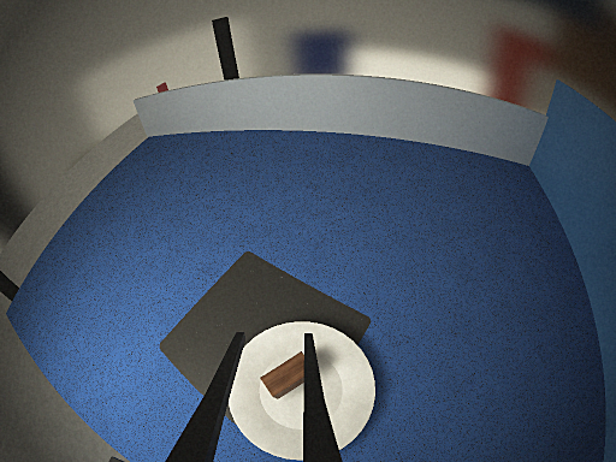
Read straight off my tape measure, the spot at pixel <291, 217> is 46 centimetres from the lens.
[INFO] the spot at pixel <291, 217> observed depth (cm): 46
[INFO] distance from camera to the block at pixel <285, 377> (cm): 25
